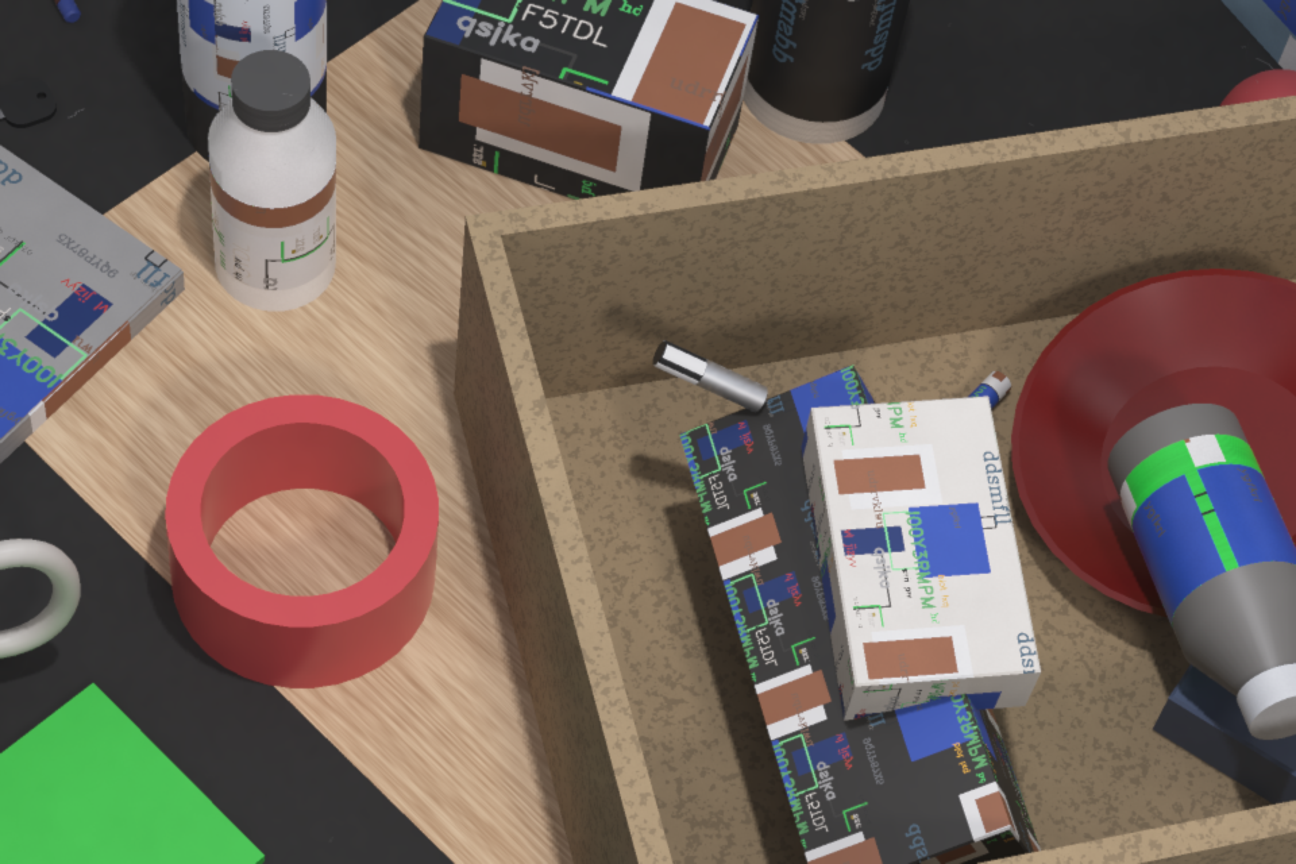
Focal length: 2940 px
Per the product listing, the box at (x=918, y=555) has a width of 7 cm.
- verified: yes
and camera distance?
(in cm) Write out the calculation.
Real size ≈ 7.0 cm (given)
Endpoints: (822, 571), (1015, 541)
Apparent size = √((1015 − 822)² + (571 − 541)²) = 195 px
Distance from the camera = focal length × real size ÷ apparent size = 2940 × 7.0 ÷ 195 = 105.5 cm
